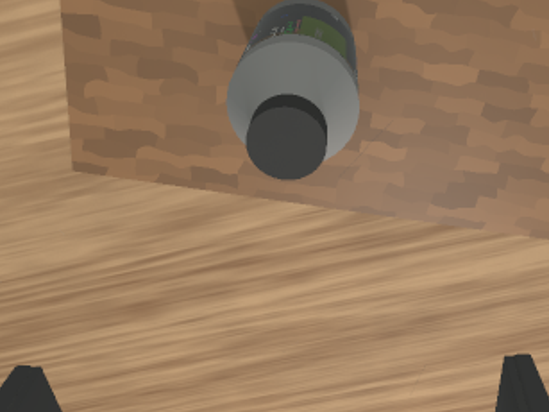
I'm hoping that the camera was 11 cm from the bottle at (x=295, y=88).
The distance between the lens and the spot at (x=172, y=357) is 45 cm.
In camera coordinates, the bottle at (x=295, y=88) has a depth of 22 cm.
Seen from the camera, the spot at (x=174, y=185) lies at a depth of 37 cm.
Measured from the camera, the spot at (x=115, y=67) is 34 cm away.
